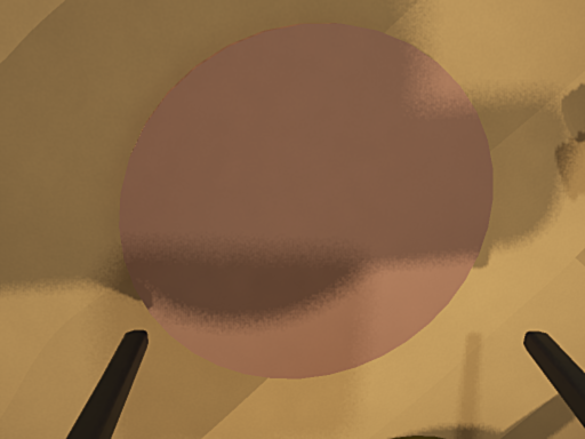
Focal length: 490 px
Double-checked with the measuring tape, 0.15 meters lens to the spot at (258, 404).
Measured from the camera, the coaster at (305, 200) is 0.122 meters away.
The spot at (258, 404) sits 0.15 meters from the camera.
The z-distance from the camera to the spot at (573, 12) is 0.121 meters.
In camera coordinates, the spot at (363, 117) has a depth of 0.117 meters.
